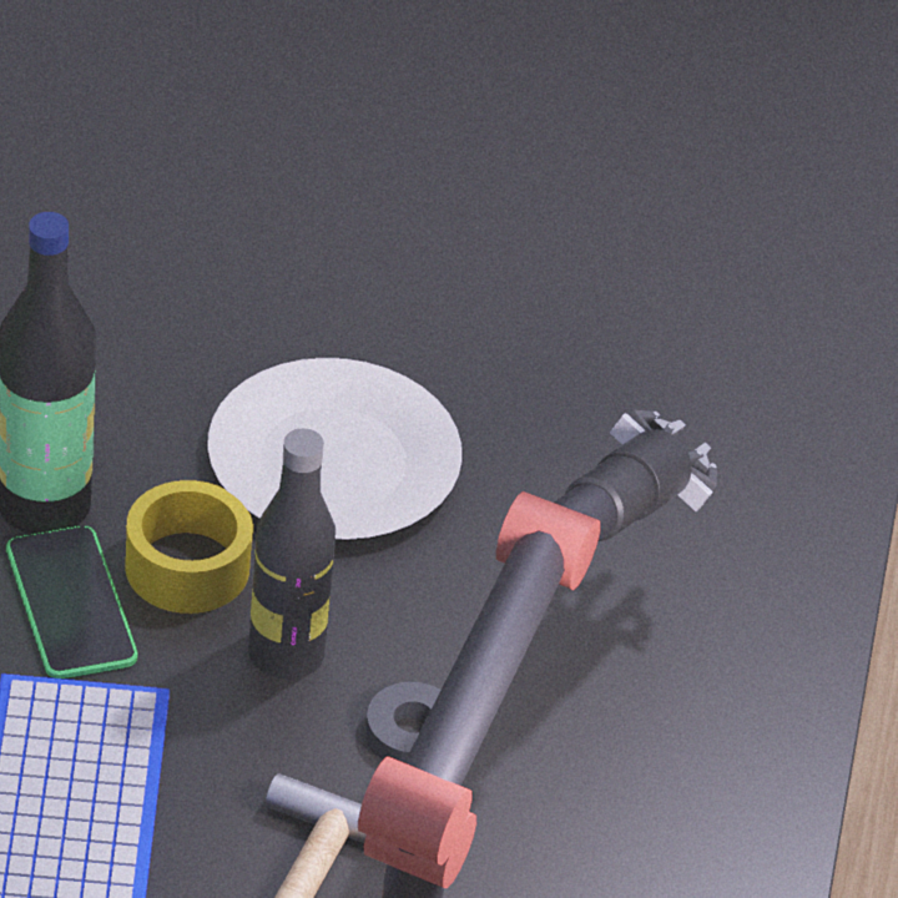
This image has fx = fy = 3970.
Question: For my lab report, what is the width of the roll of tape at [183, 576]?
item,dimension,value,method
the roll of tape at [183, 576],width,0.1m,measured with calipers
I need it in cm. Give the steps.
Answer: Actual size = 10.0 cm (your figure)
So the width is 10.0 cm.
